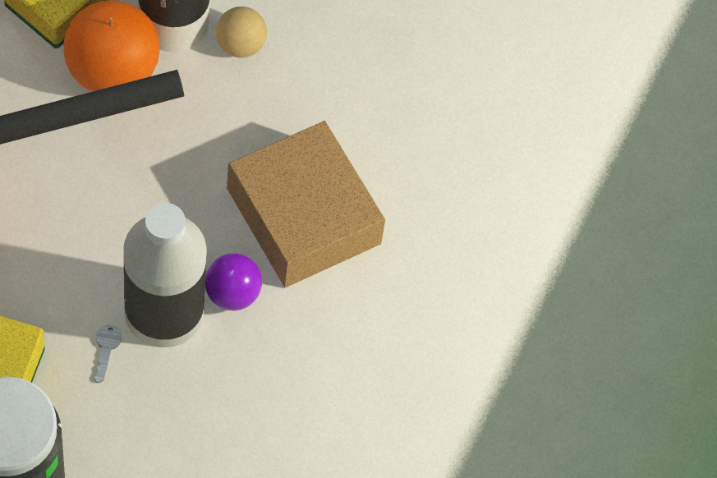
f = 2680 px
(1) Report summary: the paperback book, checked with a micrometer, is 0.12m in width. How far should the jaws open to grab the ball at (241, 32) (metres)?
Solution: 0.04
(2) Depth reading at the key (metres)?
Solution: 2.13
